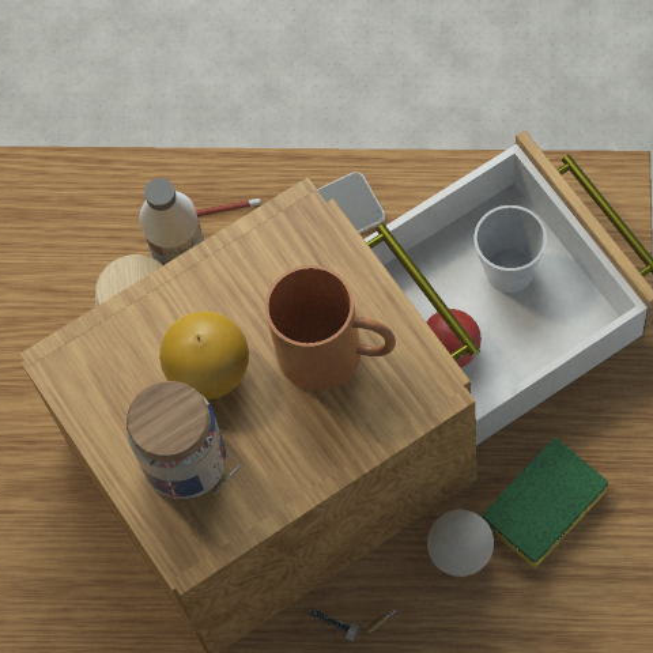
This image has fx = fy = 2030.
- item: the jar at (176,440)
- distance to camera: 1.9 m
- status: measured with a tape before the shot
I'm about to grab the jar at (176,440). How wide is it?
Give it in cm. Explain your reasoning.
Depth ~ 190.0 cm (your figure)
Endpoints: (136, 459), (216, 420)
Apparent size = sqrt((216 - 136)**2 + (459 - 420)**2) = 89 px
Physical size = depth * apparent size / focal length = 190.0 * 89 / 2030 = 8.3 cm
